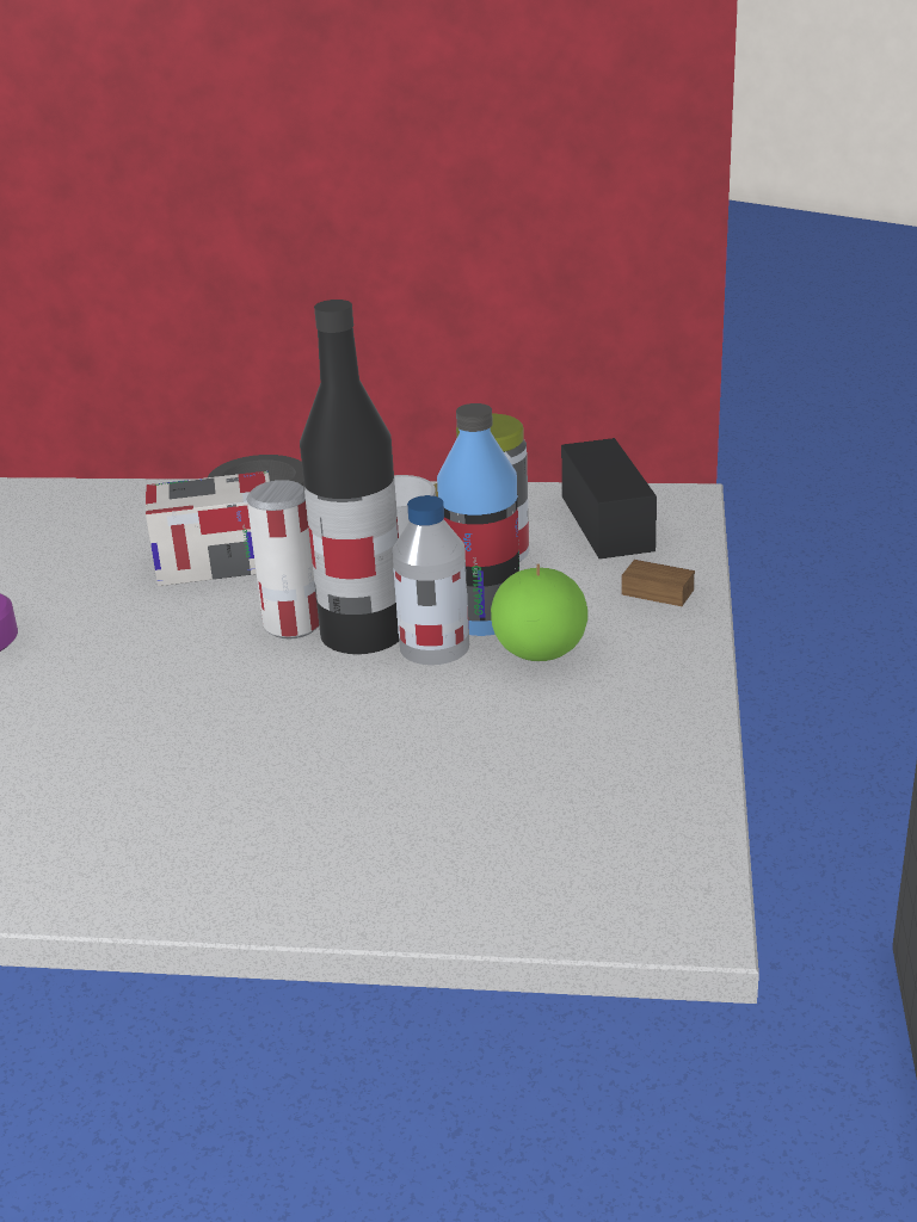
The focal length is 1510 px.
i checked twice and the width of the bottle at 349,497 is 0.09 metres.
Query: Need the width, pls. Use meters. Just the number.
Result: 0.09
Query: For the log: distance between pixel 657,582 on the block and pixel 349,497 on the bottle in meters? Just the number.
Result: 0.37
